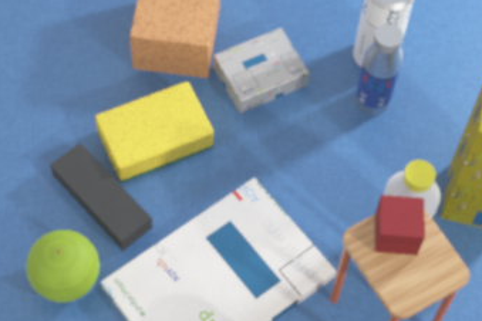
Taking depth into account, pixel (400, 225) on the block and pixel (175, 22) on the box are 40.4 cm apart.
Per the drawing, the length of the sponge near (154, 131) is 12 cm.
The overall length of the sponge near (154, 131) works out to 12 cm.
